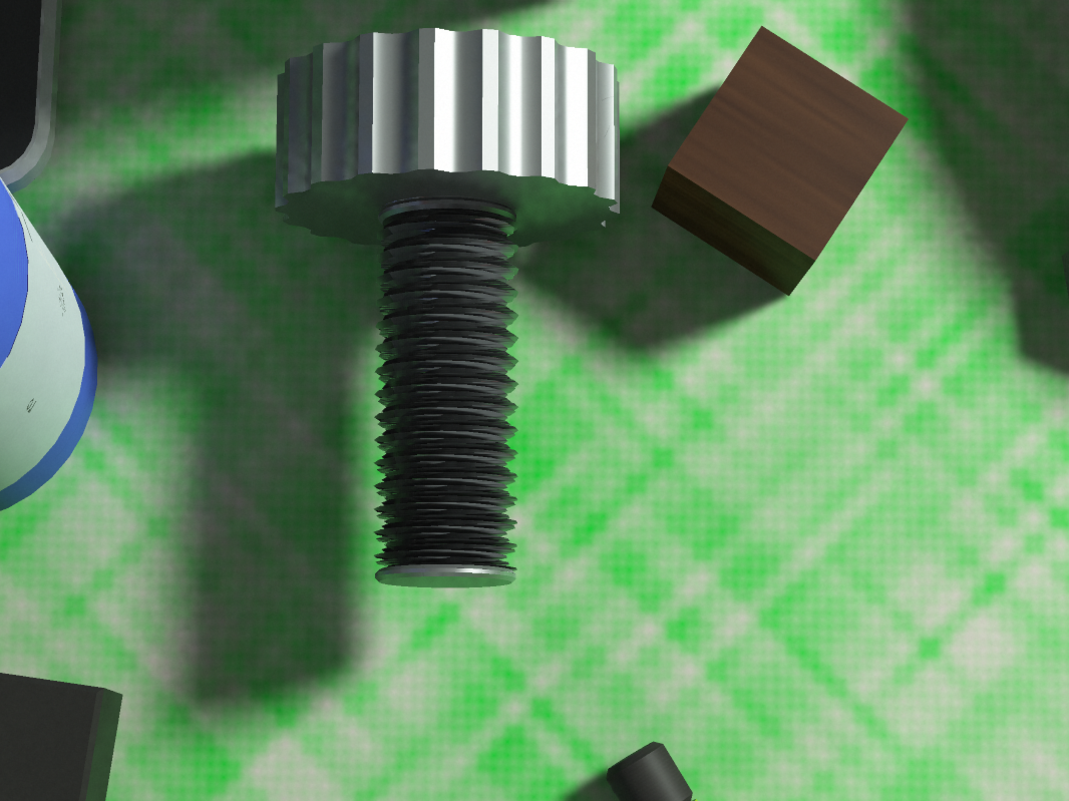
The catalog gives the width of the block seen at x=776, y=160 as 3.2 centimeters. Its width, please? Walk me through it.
Actual size = 3.2 cm (from the question)
So the width is 3.2 cm.
